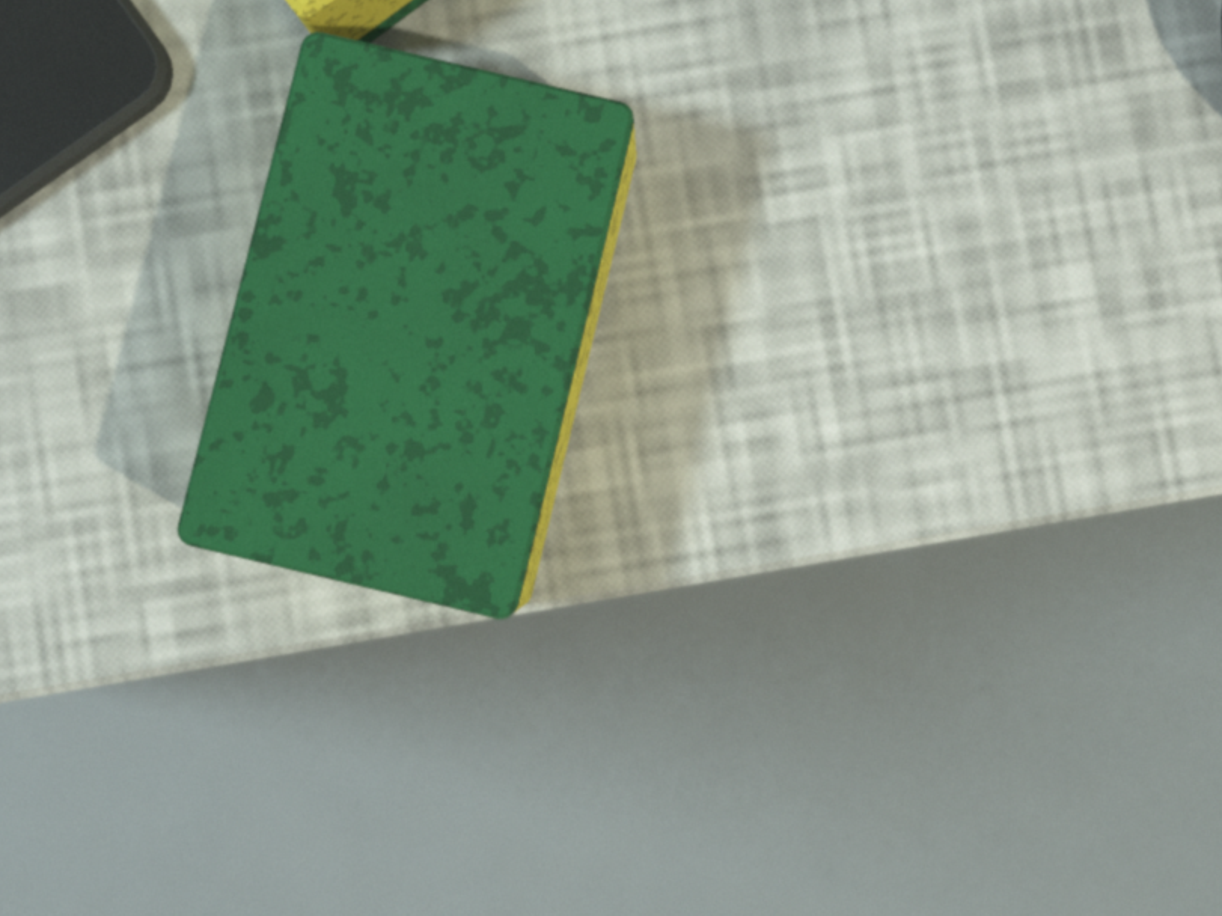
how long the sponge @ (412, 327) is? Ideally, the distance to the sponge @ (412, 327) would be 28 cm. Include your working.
Depth ≈ 32.4 cm
Opposite edges: (349, 584), (472, 68)
Size in the image = sqrt((472 - 349)^2 + (584 - 68)^2) = 530 px
Focal length ≈ 1630 px
Real size = depth * size in the image / focal length = 32.4 * 530 / 1630 = 10.5 cm
